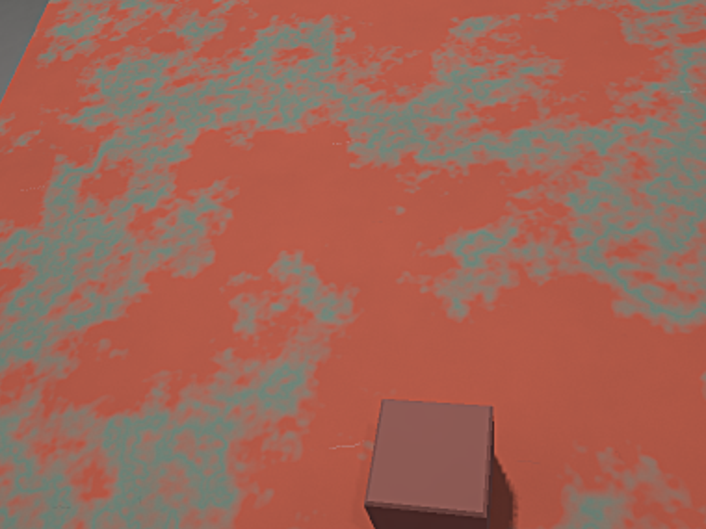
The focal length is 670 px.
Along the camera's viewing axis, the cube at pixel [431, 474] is 18.5 centimetres out.
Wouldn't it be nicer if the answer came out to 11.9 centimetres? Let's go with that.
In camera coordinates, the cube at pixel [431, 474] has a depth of 18.5 centimetres.
